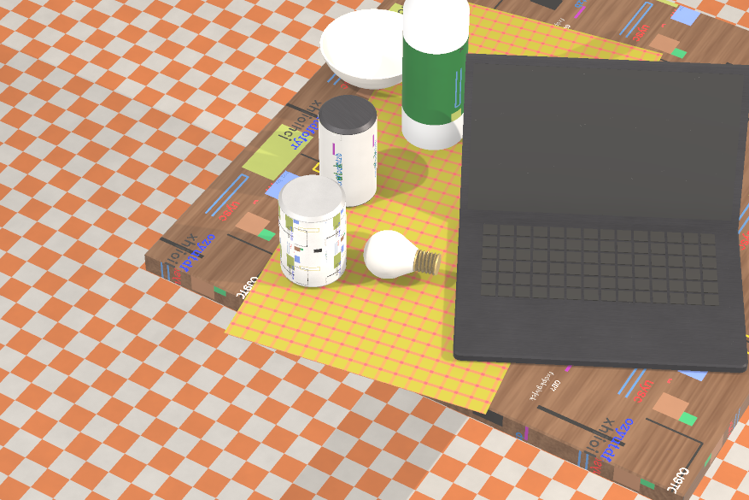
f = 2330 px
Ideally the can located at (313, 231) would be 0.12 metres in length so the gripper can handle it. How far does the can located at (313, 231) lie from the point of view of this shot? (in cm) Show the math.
Real size ≈ 12.5 cm
Edges: (311, 175), (313, 286)
Size in pixels = √((313 − 311)² + (286 − 175)²) = 111 px
Depth = focal length × real size / size in pixels = 2330 × 12.5 / 111 = 262.4 cm
